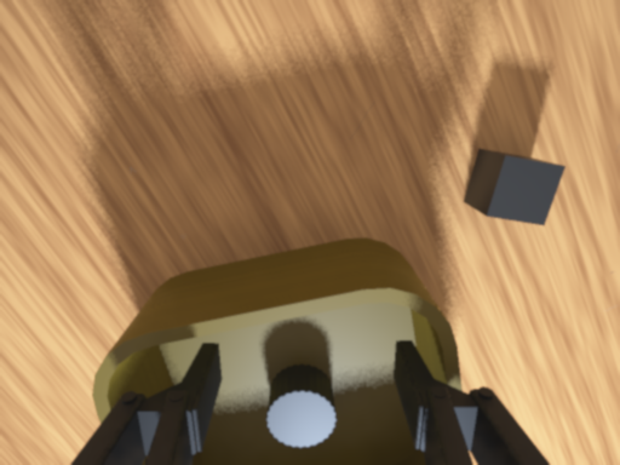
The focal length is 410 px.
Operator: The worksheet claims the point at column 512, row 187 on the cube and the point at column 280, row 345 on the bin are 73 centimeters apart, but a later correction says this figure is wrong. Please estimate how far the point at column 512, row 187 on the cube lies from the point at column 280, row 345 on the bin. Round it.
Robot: 12 centimeters
